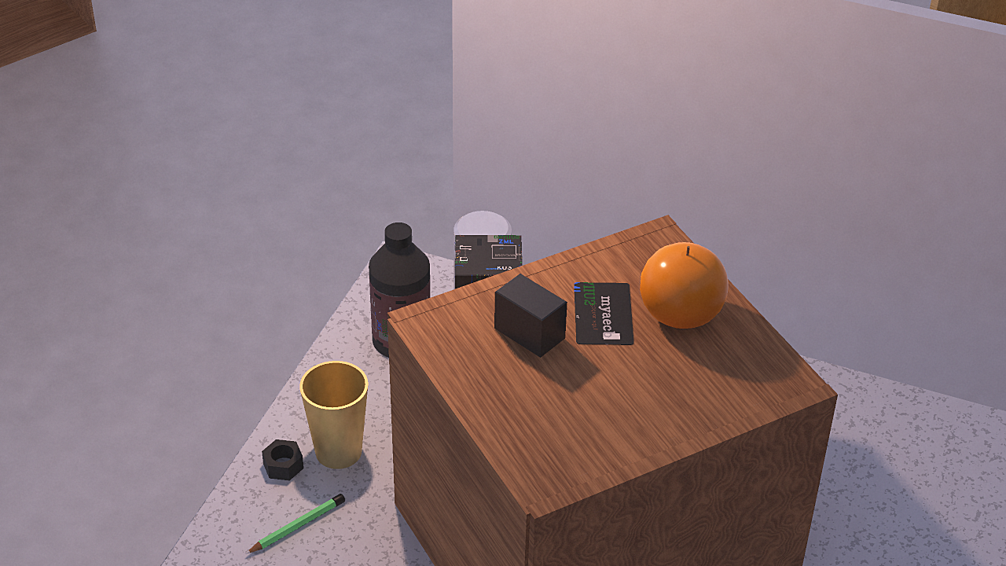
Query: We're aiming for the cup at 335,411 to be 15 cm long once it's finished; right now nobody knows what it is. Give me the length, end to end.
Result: 12 cm
